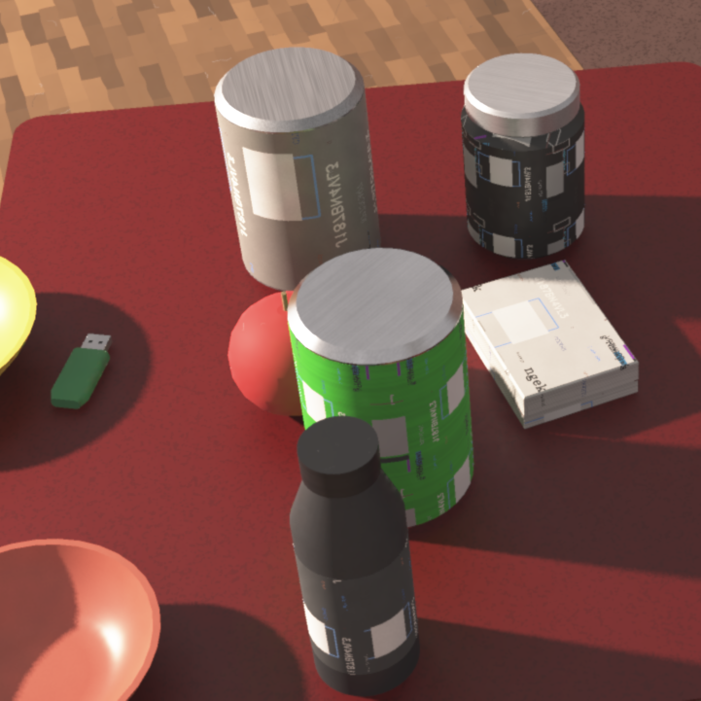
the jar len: 0.108 m.
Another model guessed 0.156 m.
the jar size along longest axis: 0.108 m.
